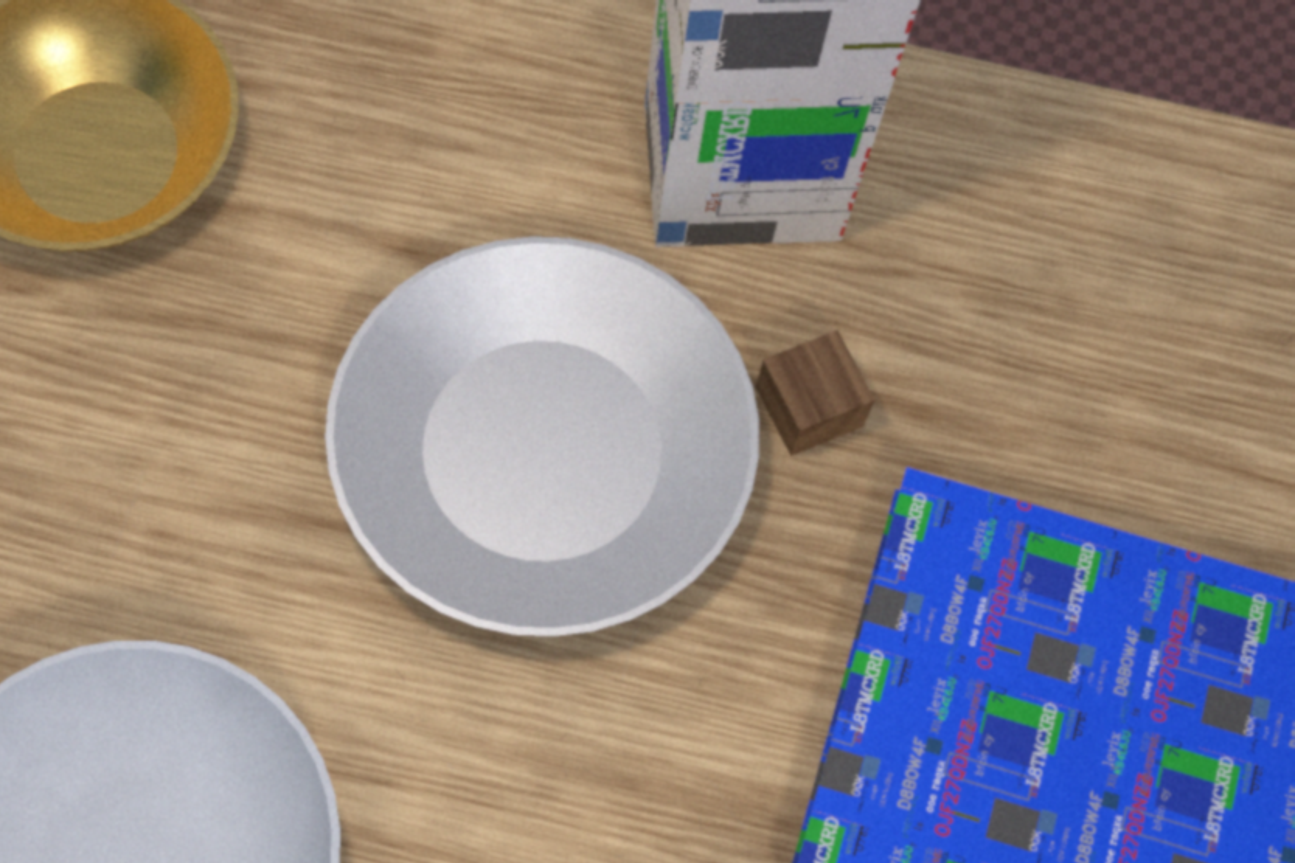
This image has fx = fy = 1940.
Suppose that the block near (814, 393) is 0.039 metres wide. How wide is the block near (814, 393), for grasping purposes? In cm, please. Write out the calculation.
Physical span = 3.9 cm (from the question)
There's nothing to calculate: the width is 3.9 cm.
